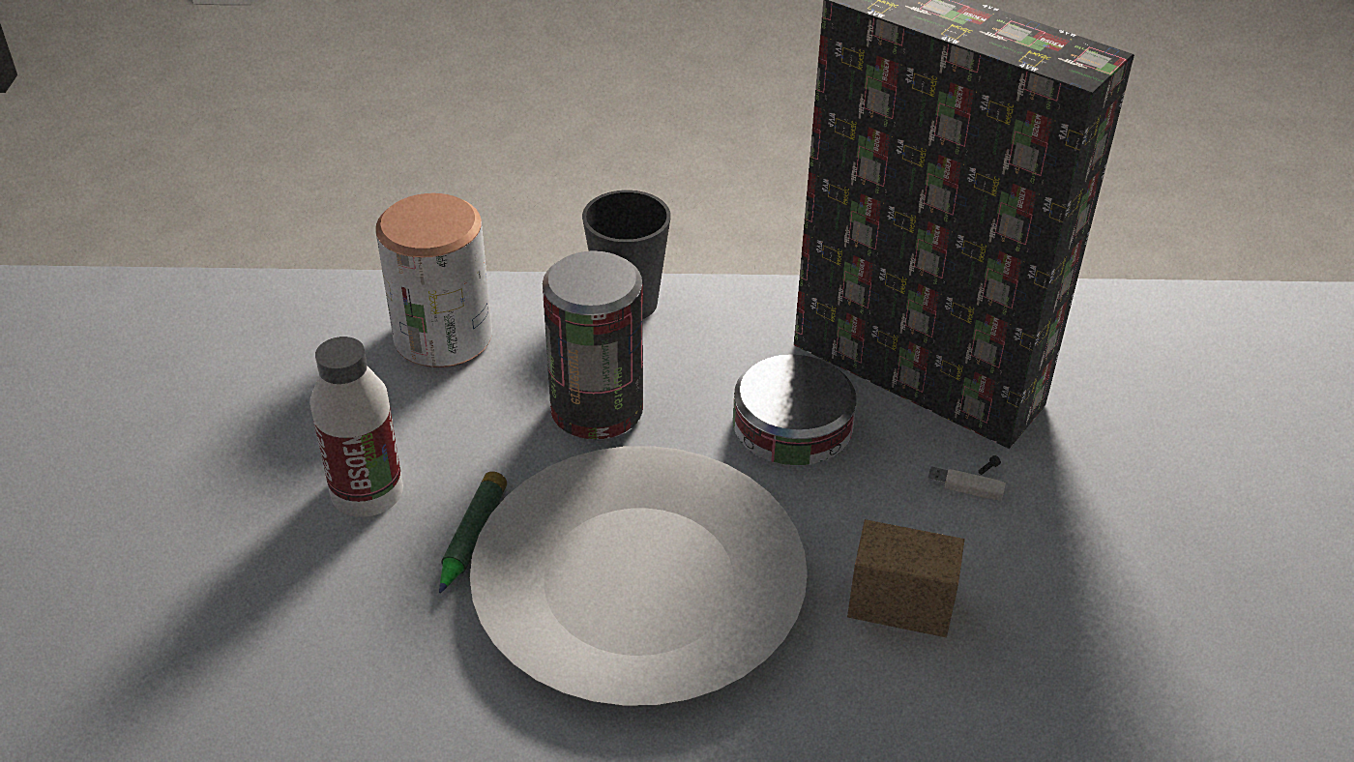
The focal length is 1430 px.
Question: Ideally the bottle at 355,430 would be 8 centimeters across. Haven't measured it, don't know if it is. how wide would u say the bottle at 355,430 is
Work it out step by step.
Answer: Depth ≈ 90.3 cm
Opposite edges: (316, 433), (391, 419)
Span in pixels = √((391 - 316)² + (433 - 419)²) = 76 px
Actual span = depth · span in pixels / focal length = 90.3 · 76 / 1430 = 4.8 cm
